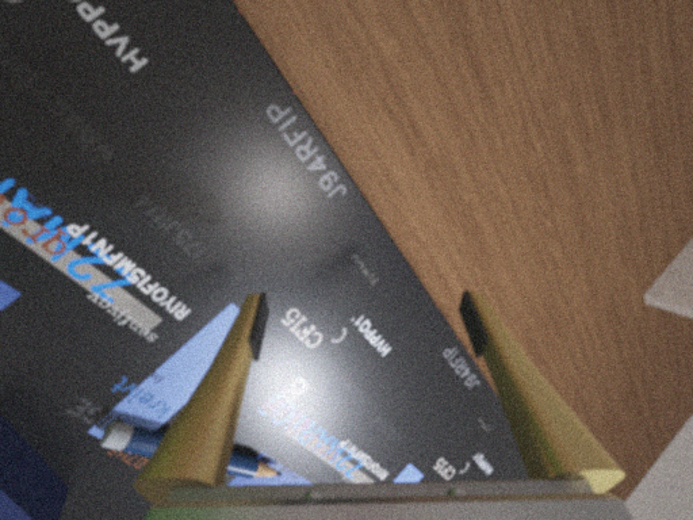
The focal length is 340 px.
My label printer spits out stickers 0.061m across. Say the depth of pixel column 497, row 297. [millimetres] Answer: Around 1706 mm
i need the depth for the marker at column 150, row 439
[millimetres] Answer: Around 176 mm
